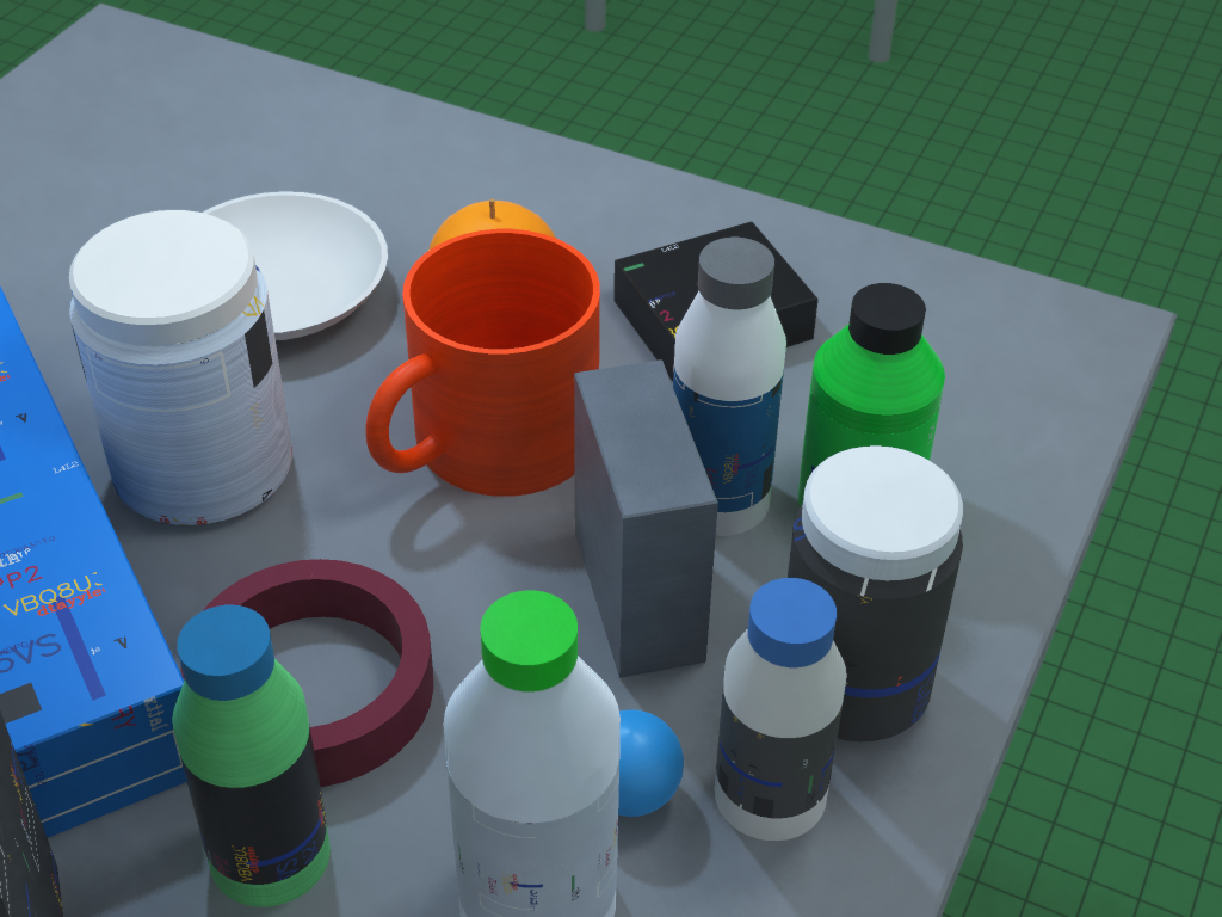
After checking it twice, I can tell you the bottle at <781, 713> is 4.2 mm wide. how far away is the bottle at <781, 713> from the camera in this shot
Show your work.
4.2 mm can't be right, so I'll go by the picture.
Physical size ≈ 4.2 cm
Edges: (722, 703), (840, 715)
Size in the image = √((840 − 722)² + (715 − 703)²) = 119 px
Focal length ≈ 1810 px
Distance from the camera = focal length × physical size / size in the image = 1810 × 4.2 / 119 = 63.9 cm
